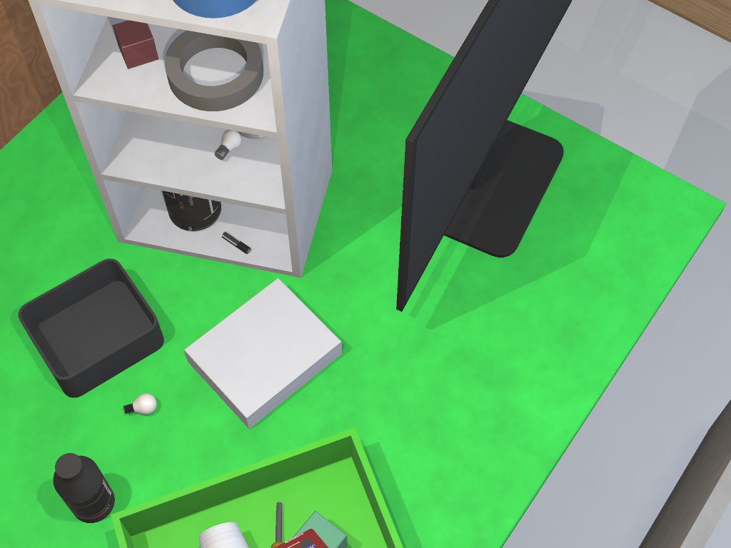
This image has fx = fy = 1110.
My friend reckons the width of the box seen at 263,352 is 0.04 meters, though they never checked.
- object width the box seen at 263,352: 0.16 meters
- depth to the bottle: 1.27 meters
